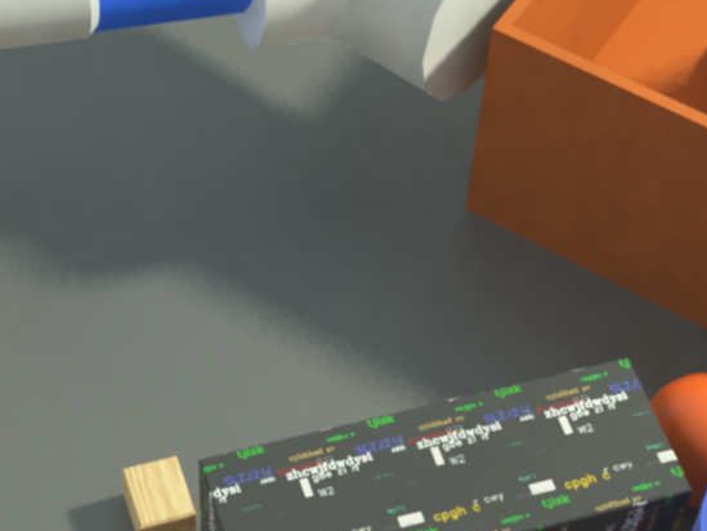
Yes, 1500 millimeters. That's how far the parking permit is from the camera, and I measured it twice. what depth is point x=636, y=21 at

1021 millimeters

